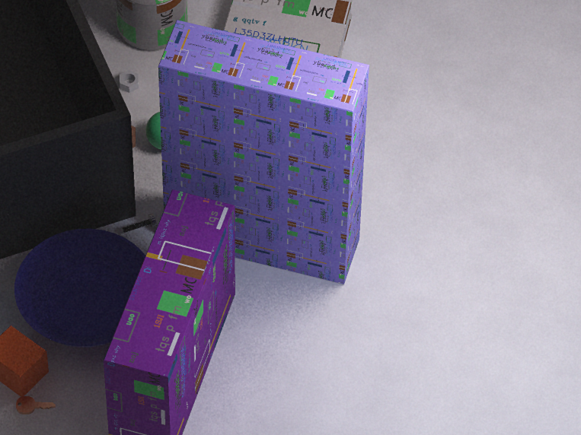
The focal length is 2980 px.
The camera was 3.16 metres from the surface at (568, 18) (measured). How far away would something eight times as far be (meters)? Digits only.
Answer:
25.28
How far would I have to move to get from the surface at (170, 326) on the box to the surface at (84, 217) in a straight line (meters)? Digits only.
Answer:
0.27
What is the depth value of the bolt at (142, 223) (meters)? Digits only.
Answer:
2.99
